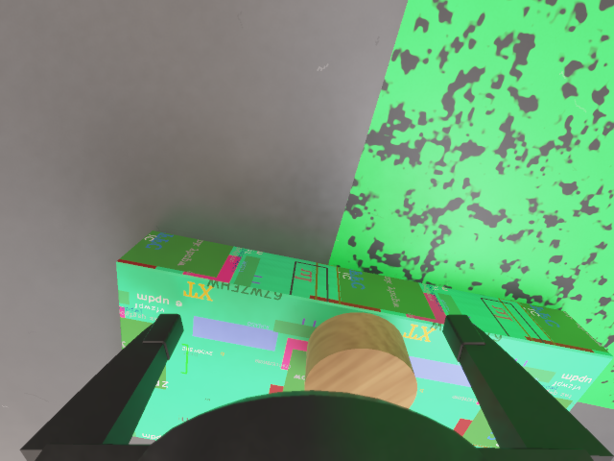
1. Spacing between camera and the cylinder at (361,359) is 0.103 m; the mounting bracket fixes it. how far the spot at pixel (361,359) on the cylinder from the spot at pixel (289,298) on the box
0.032 m.
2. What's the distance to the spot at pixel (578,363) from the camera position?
0.122 m.
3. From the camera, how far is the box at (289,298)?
0.116 m.
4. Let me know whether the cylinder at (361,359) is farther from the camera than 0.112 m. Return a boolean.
False
